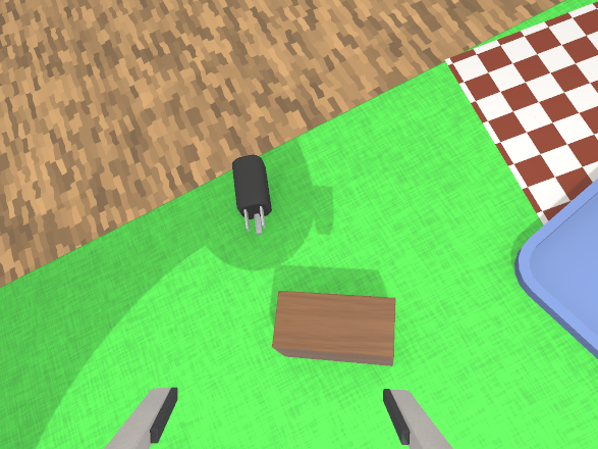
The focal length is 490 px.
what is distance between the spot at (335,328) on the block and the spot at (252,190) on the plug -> 13 cm.
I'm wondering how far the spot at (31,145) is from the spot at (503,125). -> 150.3 cm.
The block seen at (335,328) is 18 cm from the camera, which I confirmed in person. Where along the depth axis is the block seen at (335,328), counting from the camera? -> 18 cm.
